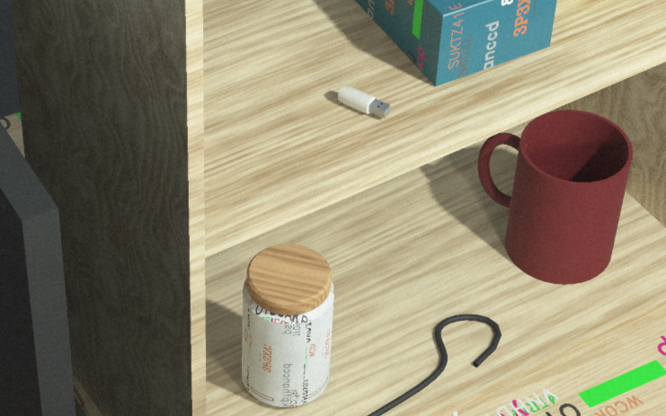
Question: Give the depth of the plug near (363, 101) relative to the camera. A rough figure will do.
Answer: Approximately 1.3 m.

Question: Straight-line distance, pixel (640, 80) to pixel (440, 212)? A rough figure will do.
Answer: Approximately 0.2 m.

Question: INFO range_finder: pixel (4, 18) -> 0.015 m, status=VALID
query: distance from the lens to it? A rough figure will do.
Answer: Roughly 2.9 m. The 0.015 m figure must have the wrong number or unit.

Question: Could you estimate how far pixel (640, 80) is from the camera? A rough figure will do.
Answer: Approximately 1.6 m.

